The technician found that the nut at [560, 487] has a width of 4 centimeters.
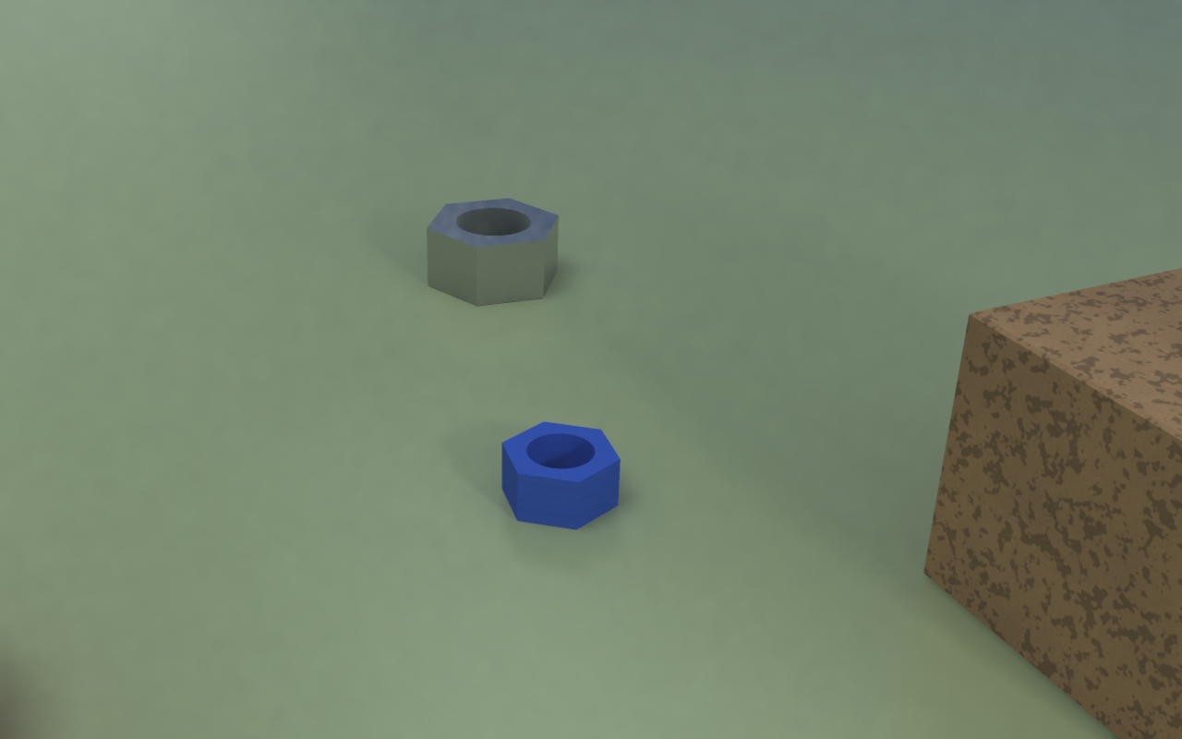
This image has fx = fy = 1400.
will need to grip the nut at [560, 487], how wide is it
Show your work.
Real span ≈ 4.0 cm (given)
So the width is 4.0 cm.
